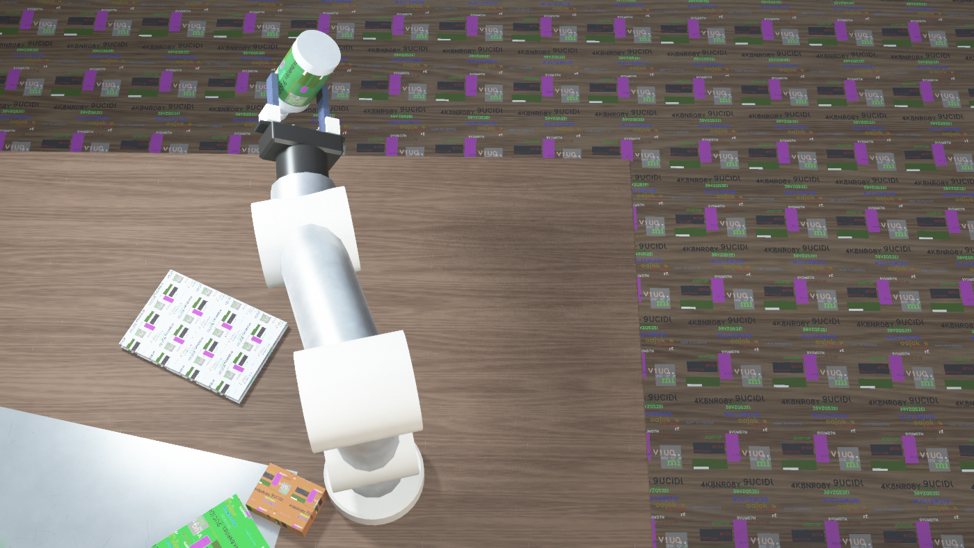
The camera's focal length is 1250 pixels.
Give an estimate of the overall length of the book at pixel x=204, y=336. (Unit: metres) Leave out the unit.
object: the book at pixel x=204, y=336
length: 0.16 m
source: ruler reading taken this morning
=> 0.16
